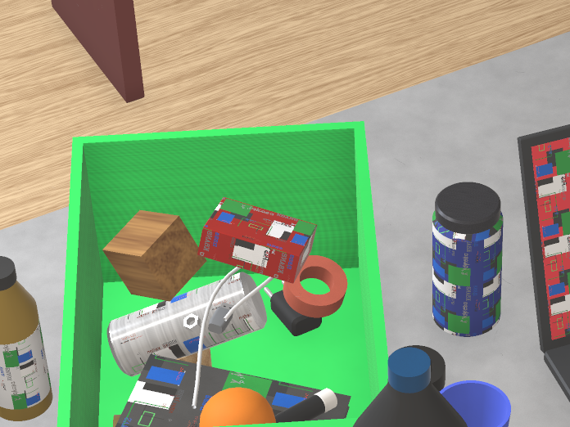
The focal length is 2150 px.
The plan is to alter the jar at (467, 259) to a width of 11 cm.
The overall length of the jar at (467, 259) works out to 15 cm.
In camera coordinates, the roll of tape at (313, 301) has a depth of 194 cm.
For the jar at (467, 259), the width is 6 cm.
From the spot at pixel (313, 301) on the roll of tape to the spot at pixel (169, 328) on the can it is 14 cm.
